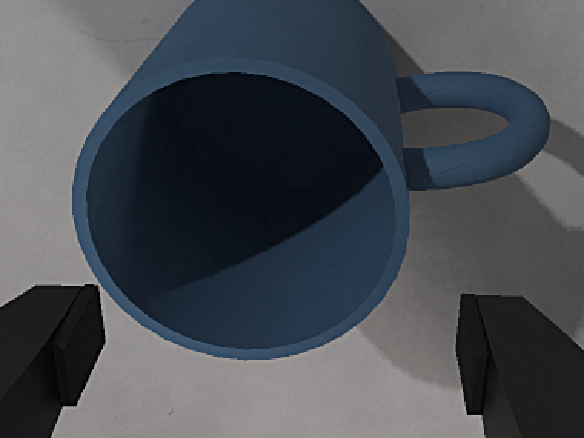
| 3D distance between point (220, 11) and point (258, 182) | 3.1 in |
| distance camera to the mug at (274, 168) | 10.9 in |
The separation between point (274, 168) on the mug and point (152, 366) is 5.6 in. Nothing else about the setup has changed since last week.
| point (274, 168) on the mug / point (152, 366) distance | 5.6 in |
